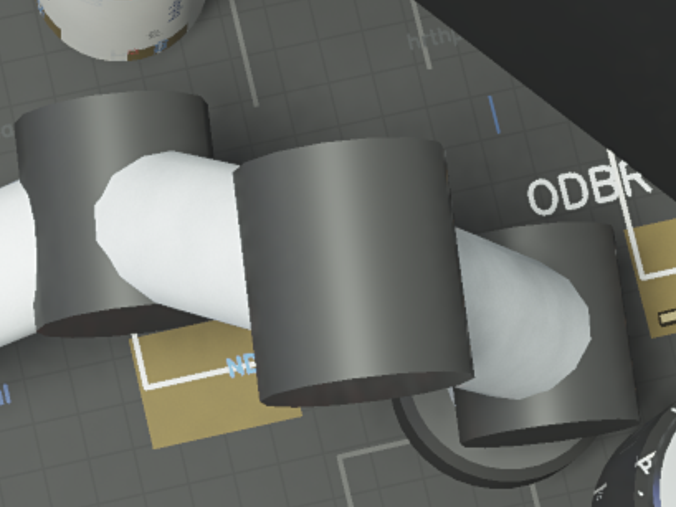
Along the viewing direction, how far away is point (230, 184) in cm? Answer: 99.7
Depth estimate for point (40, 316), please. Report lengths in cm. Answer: 105
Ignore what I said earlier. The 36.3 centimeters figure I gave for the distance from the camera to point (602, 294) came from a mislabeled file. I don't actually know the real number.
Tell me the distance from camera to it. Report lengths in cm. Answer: 113.5
